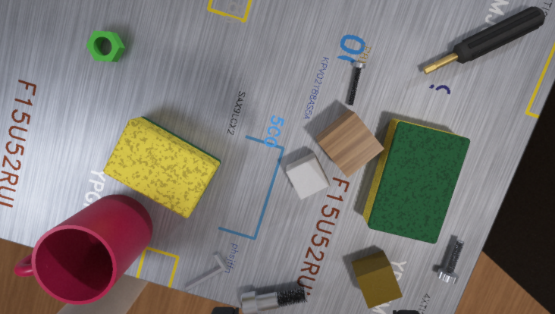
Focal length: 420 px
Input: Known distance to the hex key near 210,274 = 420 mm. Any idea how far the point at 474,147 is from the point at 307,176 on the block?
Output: about 163 mm
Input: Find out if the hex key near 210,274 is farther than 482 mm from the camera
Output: nope
